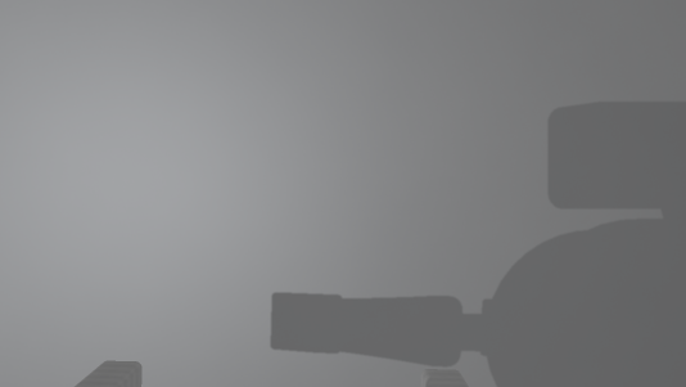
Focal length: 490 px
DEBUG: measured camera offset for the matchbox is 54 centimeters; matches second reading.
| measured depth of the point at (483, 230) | 17.2 centimeters |
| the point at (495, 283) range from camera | 17.2 centimeters |
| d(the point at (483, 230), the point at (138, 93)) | 12.9 centimeters |
